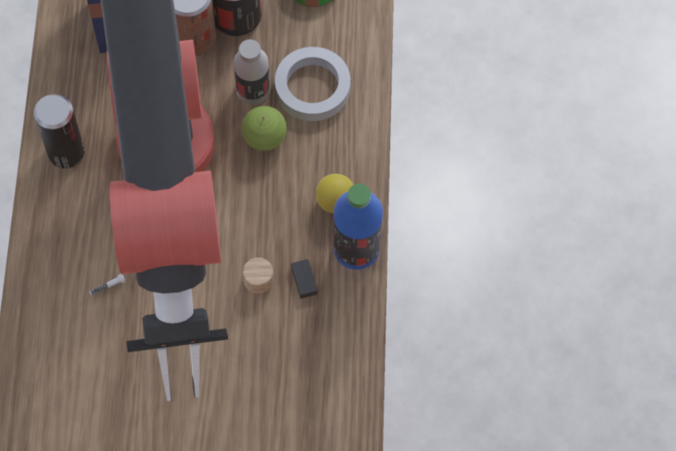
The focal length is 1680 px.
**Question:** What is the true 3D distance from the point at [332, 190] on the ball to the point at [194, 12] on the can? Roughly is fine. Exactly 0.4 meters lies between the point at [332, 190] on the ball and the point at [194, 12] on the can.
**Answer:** It's 0.4 meters.

